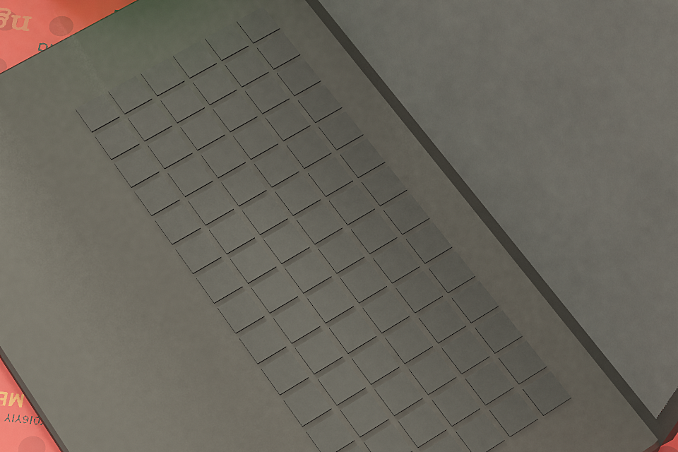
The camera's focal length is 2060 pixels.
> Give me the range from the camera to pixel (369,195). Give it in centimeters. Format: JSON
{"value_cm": 100}
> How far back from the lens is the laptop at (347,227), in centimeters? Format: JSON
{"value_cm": 99}
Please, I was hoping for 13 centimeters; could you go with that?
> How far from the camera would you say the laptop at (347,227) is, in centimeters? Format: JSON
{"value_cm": 99}
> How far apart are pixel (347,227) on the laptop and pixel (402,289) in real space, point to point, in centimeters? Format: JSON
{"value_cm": 4}
